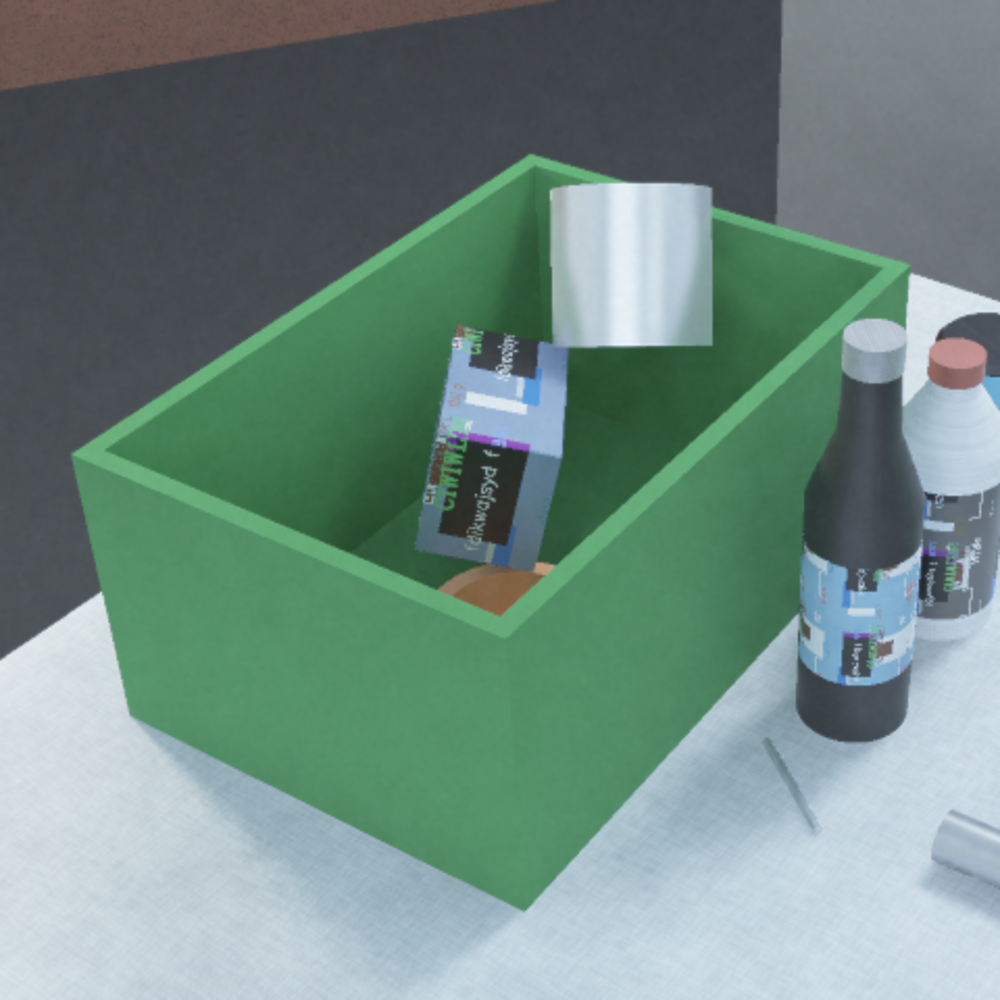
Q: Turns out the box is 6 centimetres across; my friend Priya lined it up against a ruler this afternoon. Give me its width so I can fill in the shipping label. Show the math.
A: True size = 6.0 cm (your figure)
Answer: 6.0 cm
